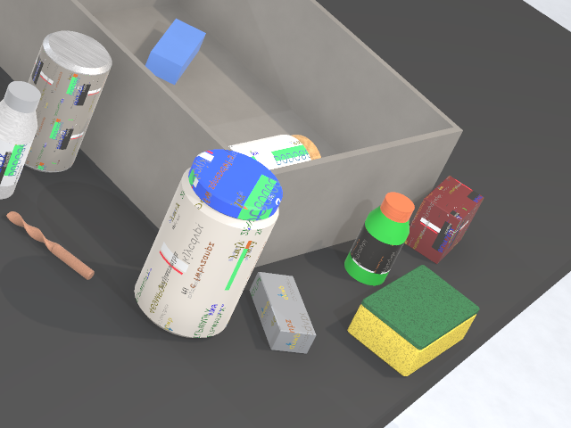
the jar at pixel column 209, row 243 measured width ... 0.09 m
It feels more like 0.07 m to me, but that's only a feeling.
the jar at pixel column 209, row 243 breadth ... 0.09 m
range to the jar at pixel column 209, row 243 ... 1.61 m
